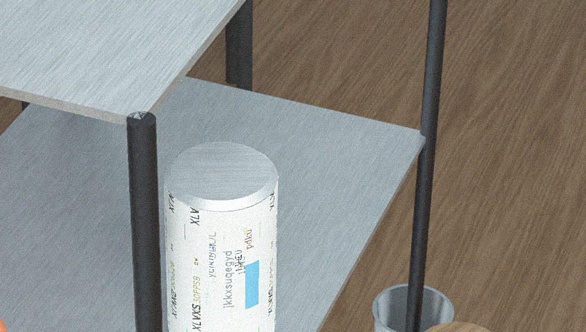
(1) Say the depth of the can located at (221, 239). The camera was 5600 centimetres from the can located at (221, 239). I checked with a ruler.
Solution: About 98.6 centimetres, going by the photo. Is 5600 centimetres a typo?
